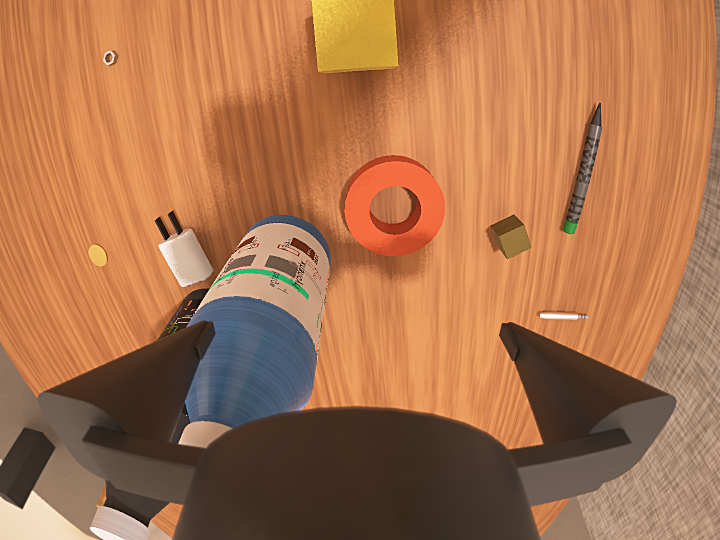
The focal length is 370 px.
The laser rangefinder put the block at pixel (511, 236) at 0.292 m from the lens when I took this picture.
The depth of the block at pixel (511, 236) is 0.292 m.
